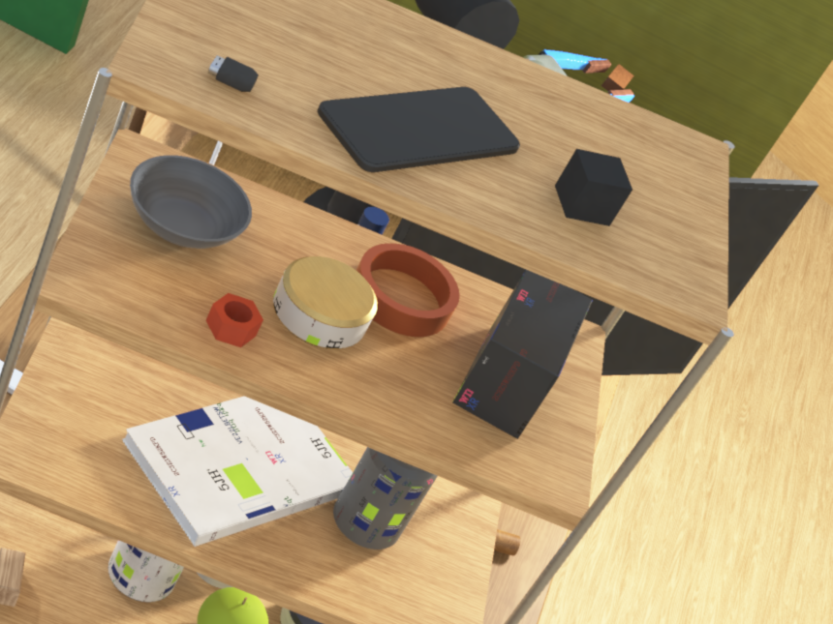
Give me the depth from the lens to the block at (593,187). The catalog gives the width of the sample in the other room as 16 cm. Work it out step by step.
True span ≈ 5.5 cm
Edges: (558, 180), (629, 194)
Span in pixels = sqrt((629 - 558)^2 + (194 - 180)^2) = 72 px
Focal length ≈ 1670 px
Depth = focal length * true span / span in pixels = 1670 * 5.5 / 72 = 127.6 cm
